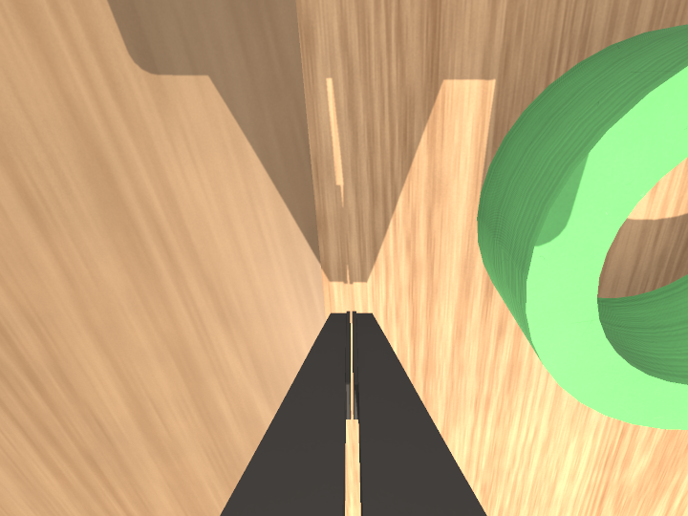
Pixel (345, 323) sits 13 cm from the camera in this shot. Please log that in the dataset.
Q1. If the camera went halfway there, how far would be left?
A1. 6.5 cm

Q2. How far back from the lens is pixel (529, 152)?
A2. 10.9 cm

